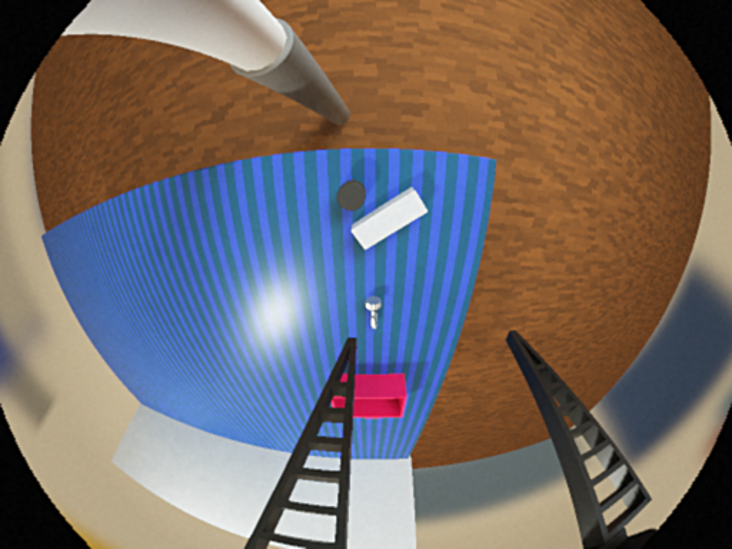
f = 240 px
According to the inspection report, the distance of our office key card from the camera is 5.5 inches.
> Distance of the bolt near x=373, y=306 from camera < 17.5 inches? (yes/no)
yes
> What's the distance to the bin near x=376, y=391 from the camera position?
17.5 inches
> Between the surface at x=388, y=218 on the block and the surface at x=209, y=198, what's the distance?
10.5 inches
